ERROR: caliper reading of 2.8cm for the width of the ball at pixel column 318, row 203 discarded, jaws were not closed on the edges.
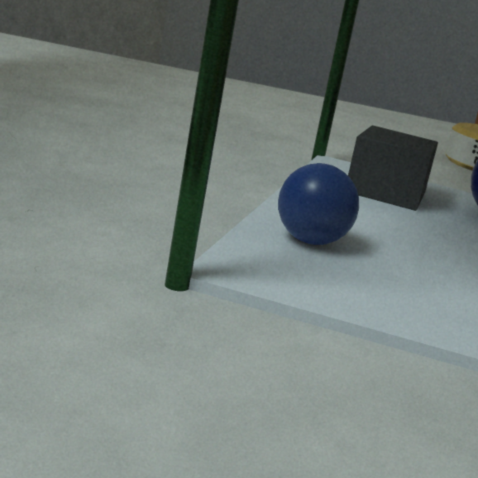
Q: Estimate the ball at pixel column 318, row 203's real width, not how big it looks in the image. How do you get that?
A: Distance: about 38.1 cm
Endpoints: (278, 203), (358, 203)
Size in pixels = 358 - 278 = 80 px
Focal length: about 750 px
Real size = distance * size in pixels / focal length = 38.1 * 80 / 750 = 4.1 cm
